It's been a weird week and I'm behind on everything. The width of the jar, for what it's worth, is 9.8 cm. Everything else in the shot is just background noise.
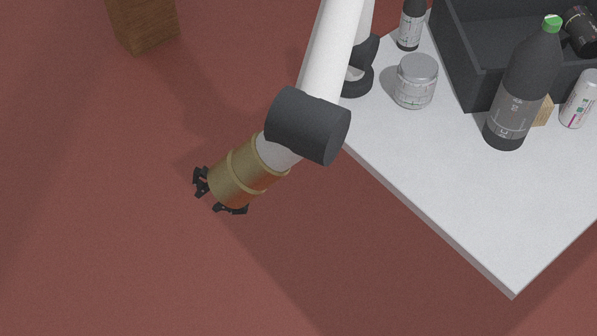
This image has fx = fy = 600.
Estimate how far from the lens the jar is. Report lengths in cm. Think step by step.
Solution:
True span = 9.8 cm (your figure)
Endpoints: (395, 76), (436, 84)
Span in the image = √((436 − 395)² + (84 − 76)²) = 42 px
Depth = focal length × true span ÷ span in the image = 600 × 9.8 ÷ 42 = 140.0 cm
